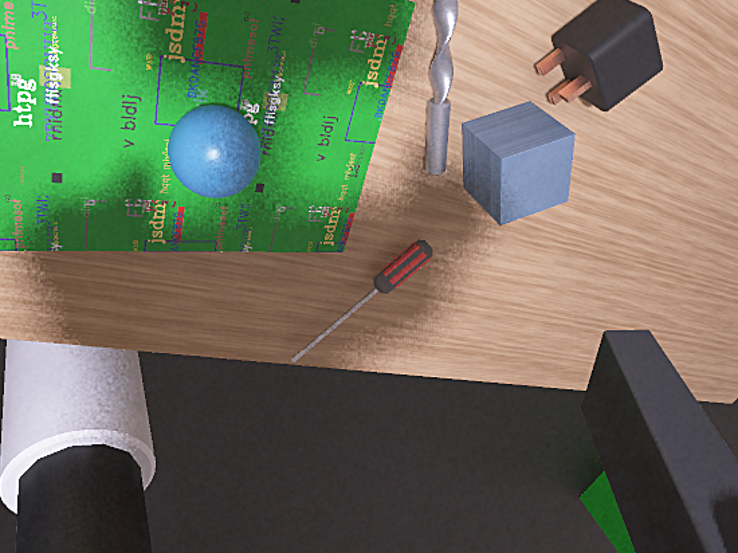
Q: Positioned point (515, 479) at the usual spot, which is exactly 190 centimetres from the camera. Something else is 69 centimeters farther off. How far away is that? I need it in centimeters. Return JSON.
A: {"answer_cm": 259}
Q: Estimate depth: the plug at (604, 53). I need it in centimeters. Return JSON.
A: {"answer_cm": 26.2}
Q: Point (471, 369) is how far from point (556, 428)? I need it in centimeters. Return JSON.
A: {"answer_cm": 150.5}
